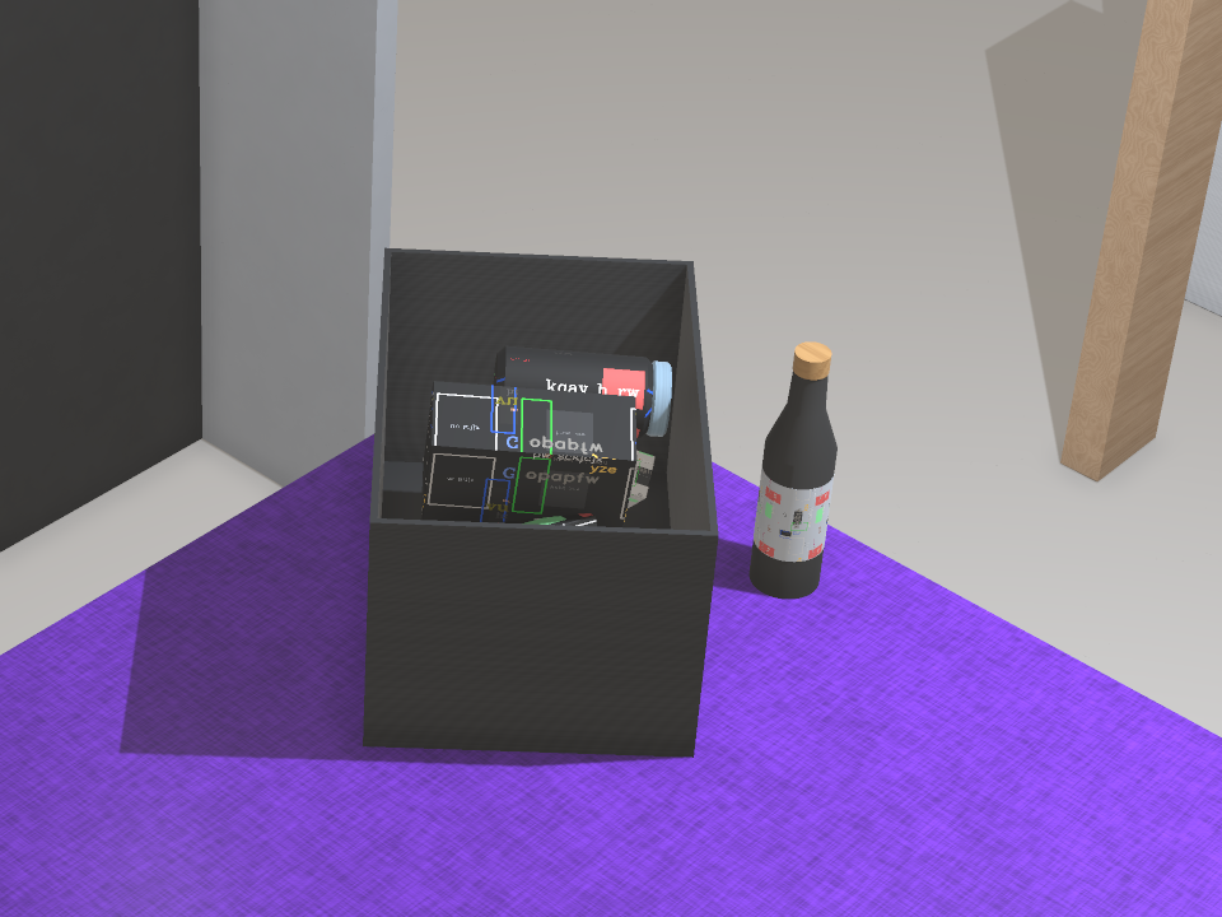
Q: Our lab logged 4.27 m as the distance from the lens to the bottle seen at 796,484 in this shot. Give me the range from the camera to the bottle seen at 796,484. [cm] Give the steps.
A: Depth = 427.0 cm (your figure)
Answer: 427.0 cm
